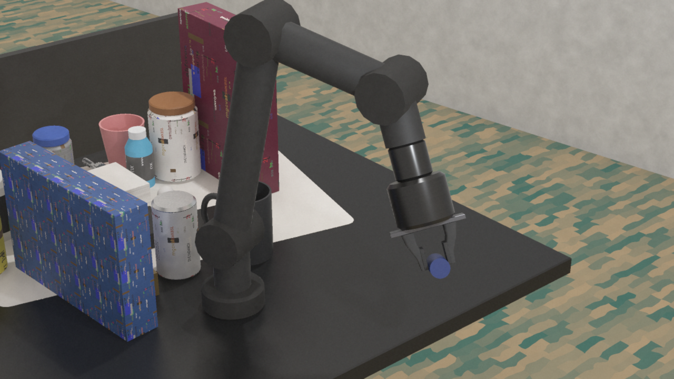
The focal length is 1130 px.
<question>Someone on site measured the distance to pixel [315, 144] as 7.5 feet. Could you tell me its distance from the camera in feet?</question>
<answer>Based on your figure, 7.5 feet.</answer>
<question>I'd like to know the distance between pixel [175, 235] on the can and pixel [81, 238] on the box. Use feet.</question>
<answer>I get 0.5 feet.</answer>
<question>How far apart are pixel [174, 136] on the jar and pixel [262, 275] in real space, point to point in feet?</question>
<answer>1.3 feet</answer>
